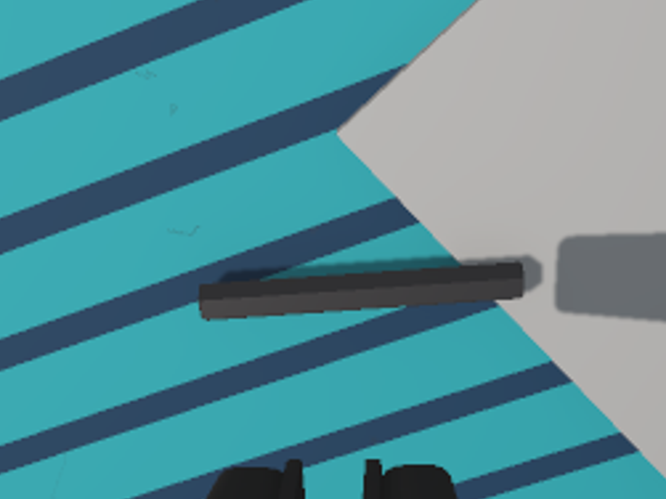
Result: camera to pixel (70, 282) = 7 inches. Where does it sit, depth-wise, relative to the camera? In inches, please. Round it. 7 inches
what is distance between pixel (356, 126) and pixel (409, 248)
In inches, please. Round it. 1 inch
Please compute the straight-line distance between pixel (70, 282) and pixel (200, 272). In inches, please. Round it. 1 inch
